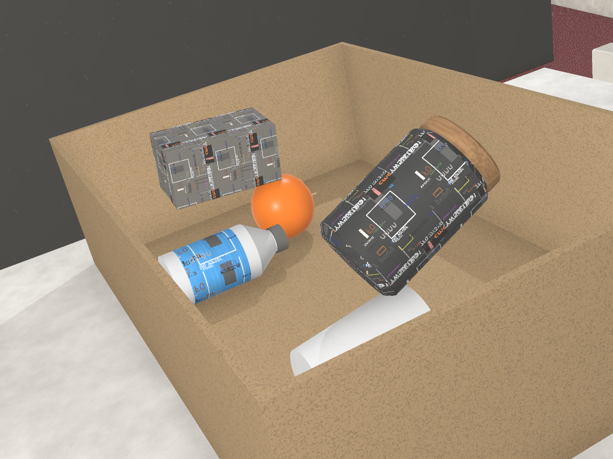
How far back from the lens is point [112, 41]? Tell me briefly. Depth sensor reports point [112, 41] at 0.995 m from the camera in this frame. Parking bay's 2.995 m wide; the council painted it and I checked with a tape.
From what you told me, 0.995 m.
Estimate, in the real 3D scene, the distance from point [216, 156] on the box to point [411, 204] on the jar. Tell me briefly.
0.275 m
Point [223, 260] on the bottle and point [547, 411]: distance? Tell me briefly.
0.332 m
